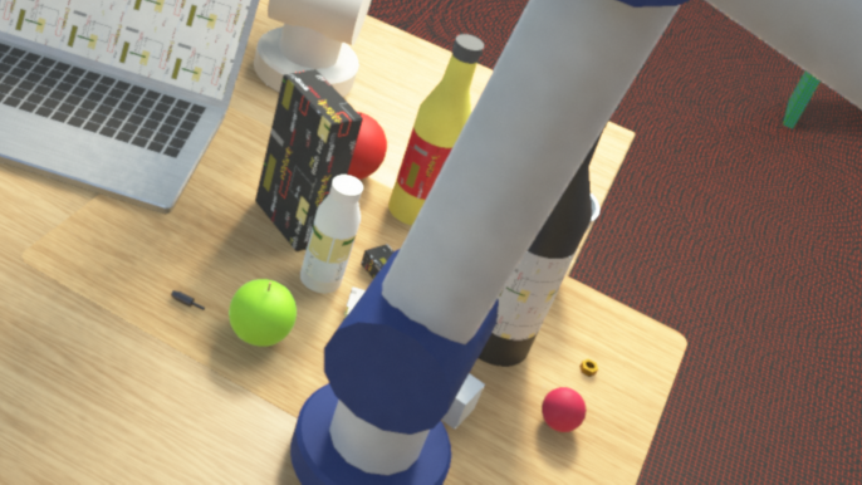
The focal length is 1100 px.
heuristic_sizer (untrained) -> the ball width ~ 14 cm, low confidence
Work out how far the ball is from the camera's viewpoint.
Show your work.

Physical size ≈ 4.1 cm
Opposite edges: (542, 409), (586, 409)
Apparent size = 586 − 542 = 44 px
Distance = focal length × physical size / apparent size = 1100 × 4.1 / 44 = 102.5 cm
